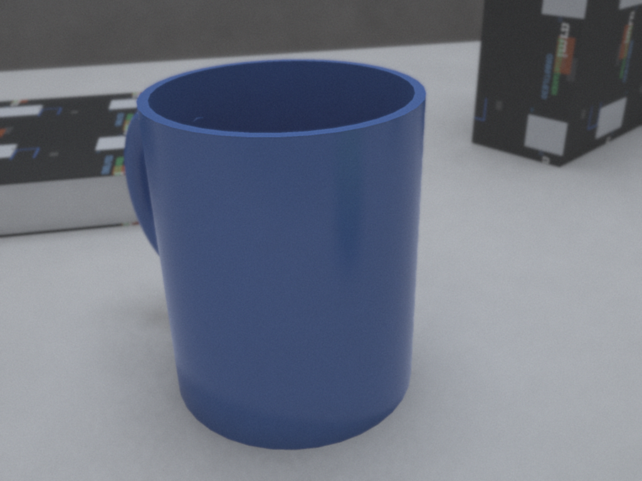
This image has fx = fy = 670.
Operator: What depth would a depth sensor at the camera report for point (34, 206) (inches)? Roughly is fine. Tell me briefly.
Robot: Close to 12 in.
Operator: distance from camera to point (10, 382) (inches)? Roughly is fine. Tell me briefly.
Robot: Point (10, 382) sits about 9 in away.
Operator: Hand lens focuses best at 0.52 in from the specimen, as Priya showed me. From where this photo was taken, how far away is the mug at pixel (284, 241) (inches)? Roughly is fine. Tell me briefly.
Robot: It's about 6 in away.
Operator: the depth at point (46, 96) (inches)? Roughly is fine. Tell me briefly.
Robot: Around 21 in.
